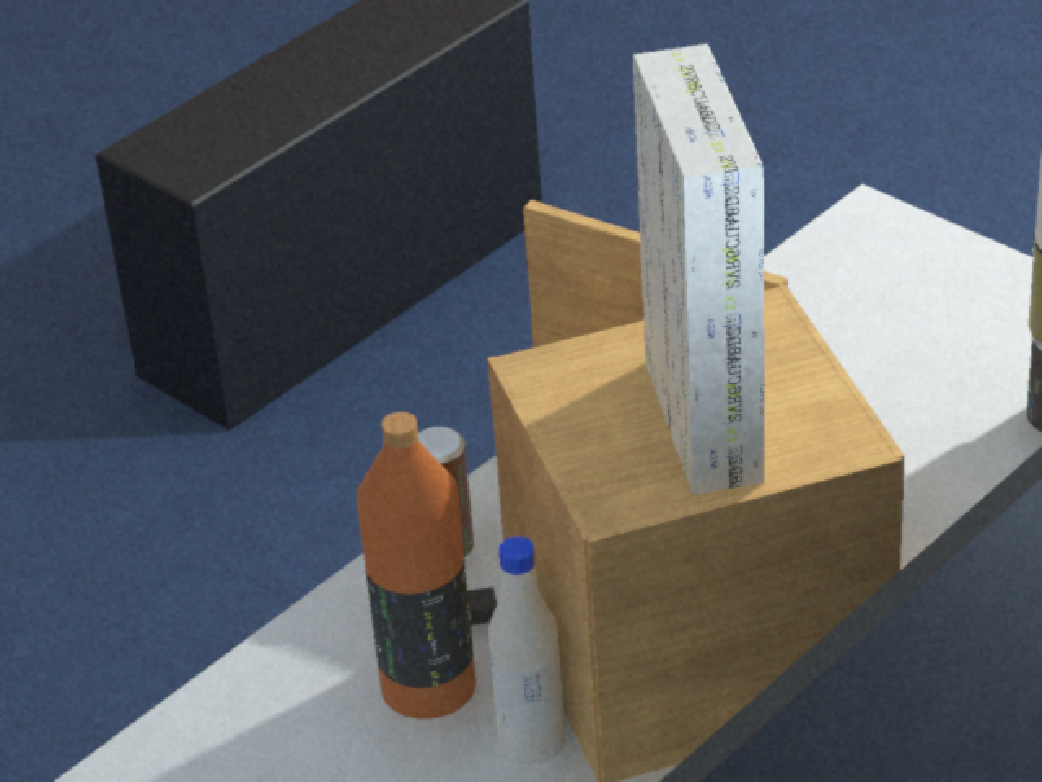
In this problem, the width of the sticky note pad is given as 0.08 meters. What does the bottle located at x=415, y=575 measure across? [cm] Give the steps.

Distance from the camera ≈ 241.2 cm
Edges: (365, 571), (462, 559)
Apparent span = √((462 - 365)² + (571 - 559)²) = 98 px
Focal length ≈ 2760 px
Actual span = distance from the camera · apparent span / focal length = 241.2 · 98 / 2760 = 8.6 cm
